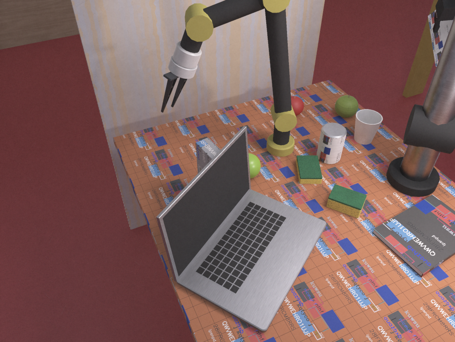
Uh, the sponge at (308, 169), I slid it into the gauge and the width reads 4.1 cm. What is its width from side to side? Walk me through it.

Real size = 4.1 cm (as stated)
So the width is 4.1 cm.
